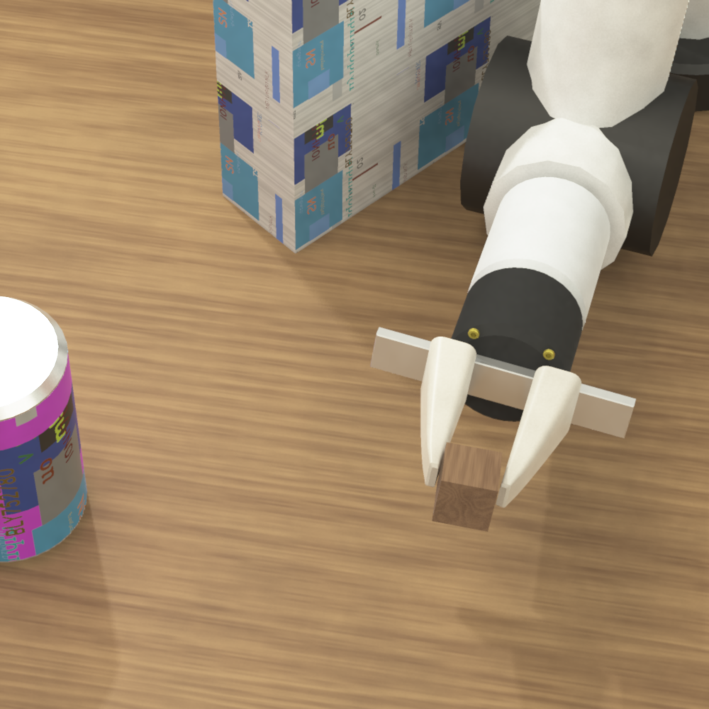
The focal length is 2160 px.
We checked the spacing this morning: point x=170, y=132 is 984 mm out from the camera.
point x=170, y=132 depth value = 984 mm
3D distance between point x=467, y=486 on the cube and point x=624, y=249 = 241 mm
